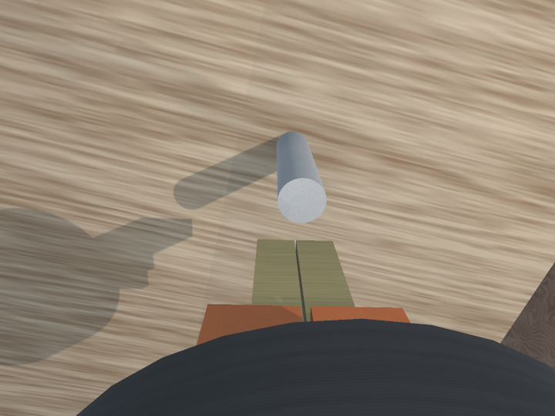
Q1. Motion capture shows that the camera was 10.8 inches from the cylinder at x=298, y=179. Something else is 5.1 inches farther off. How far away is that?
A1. 15.9 inches

